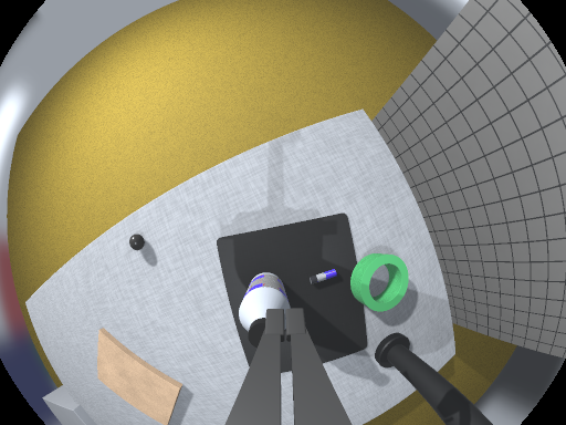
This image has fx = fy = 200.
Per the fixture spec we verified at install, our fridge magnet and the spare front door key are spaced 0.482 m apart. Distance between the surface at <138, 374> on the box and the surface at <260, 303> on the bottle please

0.447 m

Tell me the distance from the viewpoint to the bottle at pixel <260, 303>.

0.2 m

